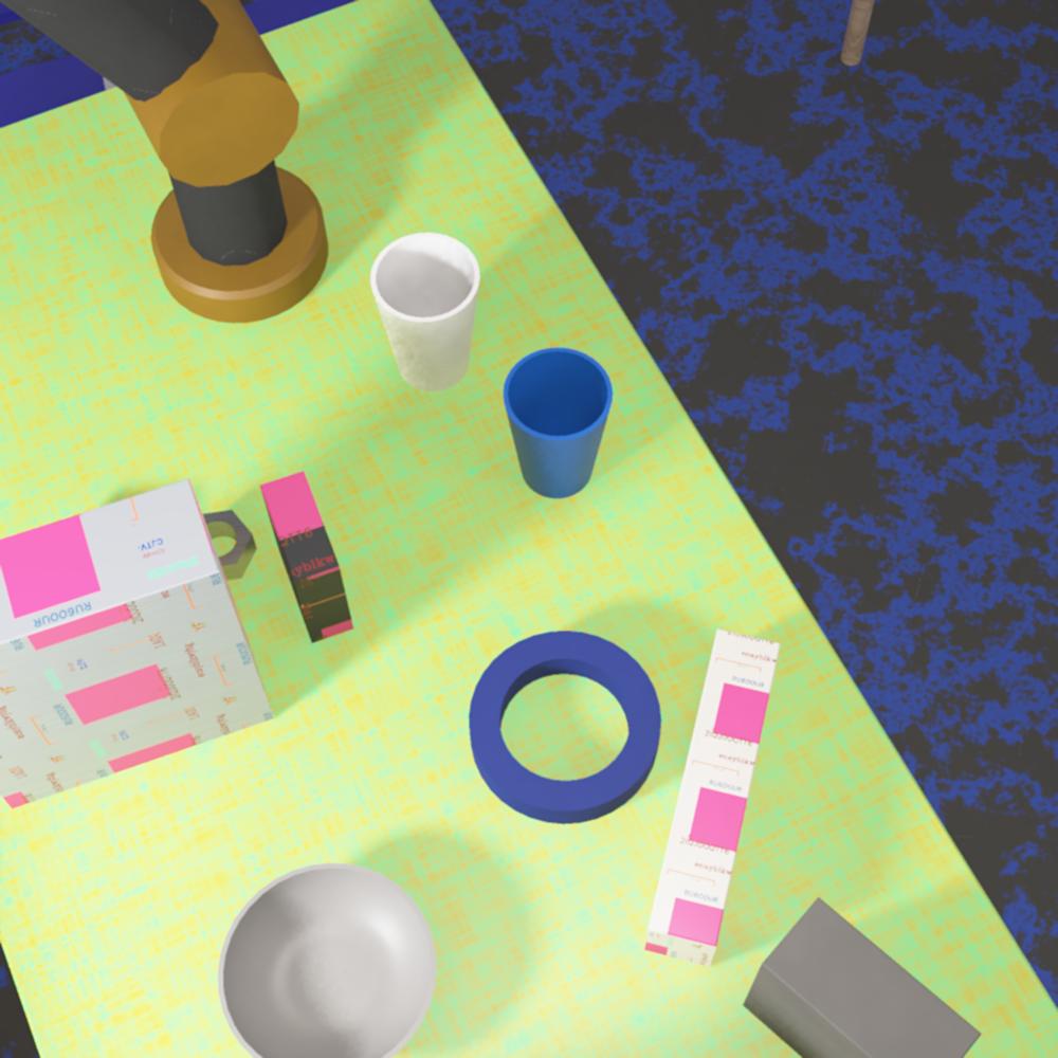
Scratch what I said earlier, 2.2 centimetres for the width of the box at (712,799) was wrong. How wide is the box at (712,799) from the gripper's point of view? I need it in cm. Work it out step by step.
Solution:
Depth: about 95.8 cm
Endpoints: (680, 790), (745, 805)
Span in pixels = sqrt((745 - 680)^2 + (805 - 790)^2) = 67 px
Focal length: about 1720 px
Real span = depth * span in pixels / focal length = 95.8 * 67 / 1720 = 3.7 cm
